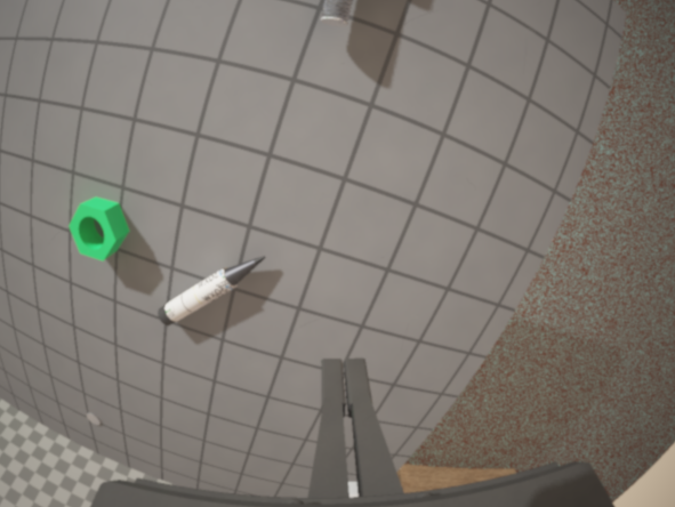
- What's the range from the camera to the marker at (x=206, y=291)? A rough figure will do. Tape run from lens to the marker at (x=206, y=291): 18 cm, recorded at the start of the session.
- 18 cm
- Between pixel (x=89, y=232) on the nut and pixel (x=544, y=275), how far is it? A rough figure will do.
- 113 cm
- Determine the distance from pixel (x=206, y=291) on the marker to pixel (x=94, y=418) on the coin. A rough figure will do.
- 22 cm
